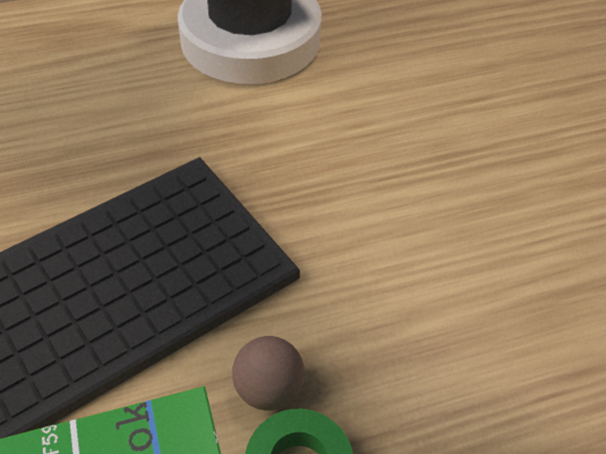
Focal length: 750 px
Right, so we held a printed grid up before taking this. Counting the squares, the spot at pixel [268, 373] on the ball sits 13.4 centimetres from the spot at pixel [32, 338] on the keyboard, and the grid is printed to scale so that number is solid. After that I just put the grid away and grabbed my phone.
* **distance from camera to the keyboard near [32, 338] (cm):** 41.1
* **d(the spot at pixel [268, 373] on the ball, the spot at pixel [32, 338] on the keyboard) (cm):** 13.4
